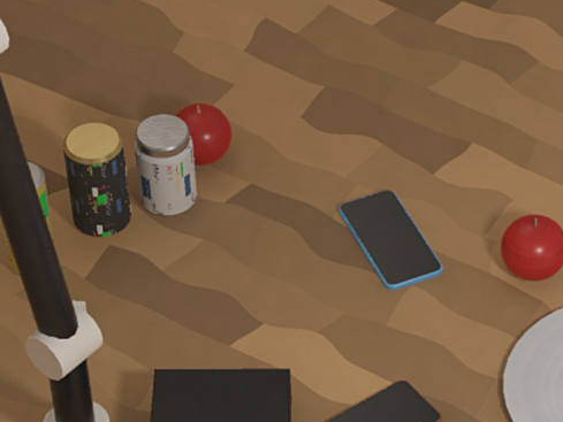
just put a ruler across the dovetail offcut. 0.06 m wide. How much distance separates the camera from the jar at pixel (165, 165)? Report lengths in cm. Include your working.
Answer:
True size ≈ 6.3 cm
Opposite edges: (137, 167), (193, 162)
Apparent size = √((193 − 137)² + (167 − 162)²) = 56 px
Focal length ≈ 2510 px
Distance from the camera = focal length × true size / apparent size = 2510 × 6.3 / 56 = 282.4 cm
